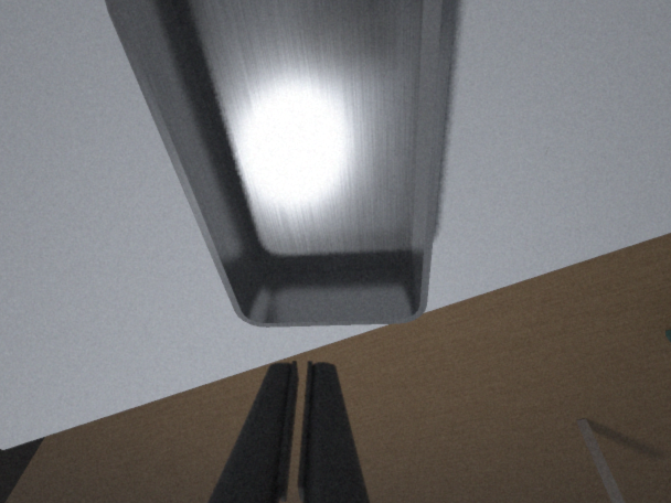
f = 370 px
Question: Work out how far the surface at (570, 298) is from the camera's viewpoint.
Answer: 1.19 metres.

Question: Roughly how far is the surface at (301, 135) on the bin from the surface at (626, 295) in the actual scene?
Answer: 1.35 metres.

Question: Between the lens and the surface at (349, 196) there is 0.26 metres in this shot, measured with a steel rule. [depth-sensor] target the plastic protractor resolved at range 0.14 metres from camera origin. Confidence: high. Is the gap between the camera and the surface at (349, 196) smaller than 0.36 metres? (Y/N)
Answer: Y.

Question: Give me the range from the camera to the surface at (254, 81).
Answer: 0.21 metres.

